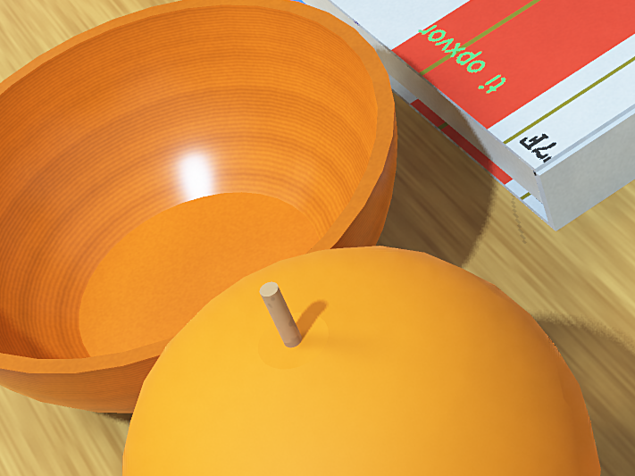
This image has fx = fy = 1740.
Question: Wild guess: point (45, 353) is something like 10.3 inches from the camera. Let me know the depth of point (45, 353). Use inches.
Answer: 12.6 inches.

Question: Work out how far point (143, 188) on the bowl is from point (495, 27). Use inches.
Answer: 3 inches.

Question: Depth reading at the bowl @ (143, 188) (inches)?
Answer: 13.7 inches.

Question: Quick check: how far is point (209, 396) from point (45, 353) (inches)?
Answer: 3.9 inches.

